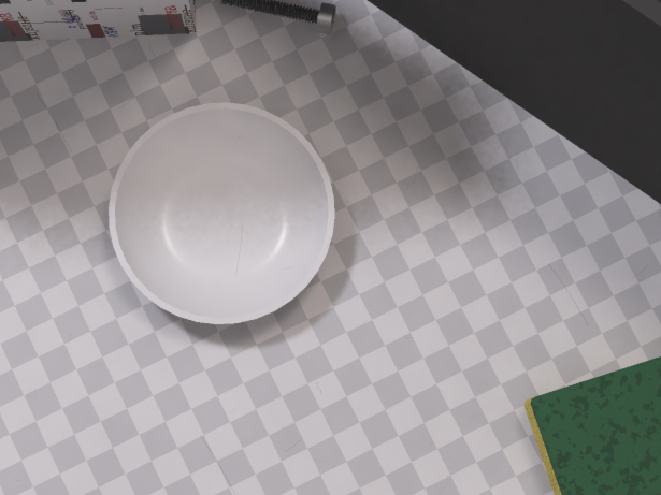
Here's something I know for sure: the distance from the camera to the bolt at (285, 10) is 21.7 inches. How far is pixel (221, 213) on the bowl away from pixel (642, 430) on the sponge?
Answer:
7.3 inches
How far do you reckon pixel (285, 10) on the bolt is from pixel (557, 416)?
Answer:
7.7 inches
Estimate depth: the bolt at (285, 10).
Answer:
21.7 inches
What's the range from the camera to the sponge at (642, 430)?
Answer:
20.2 inches
